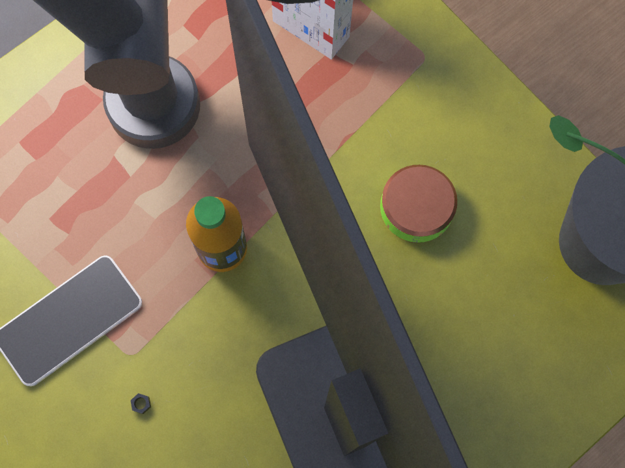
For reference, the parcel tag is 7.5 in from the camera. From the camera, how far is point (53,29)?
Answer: 43.4 in.
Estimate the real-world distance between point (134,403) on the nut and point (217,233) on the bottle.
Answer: 8.6 in.
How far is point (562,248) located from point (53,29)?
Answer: 26.1 in.
